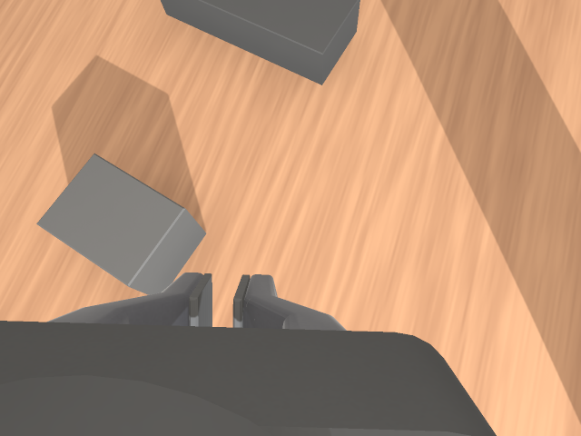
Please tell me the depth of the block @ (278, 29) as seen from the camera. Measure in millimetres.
271 mm

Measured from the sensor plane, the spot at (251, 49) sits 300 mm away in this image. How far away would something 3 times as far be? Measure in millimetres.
900 mm

